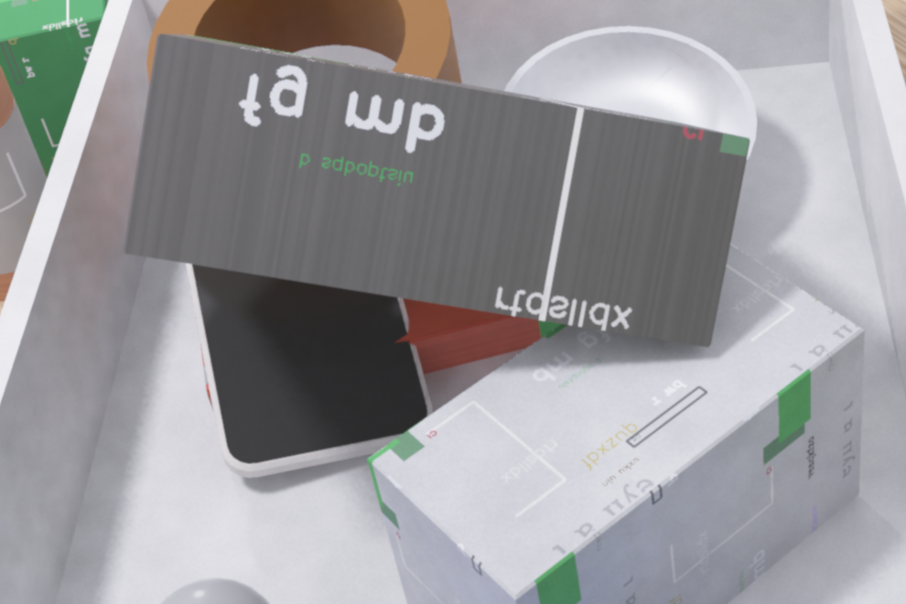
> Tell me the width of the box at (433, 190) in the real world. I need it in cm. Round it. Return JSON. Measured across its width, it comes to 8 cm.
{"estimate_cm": 8}
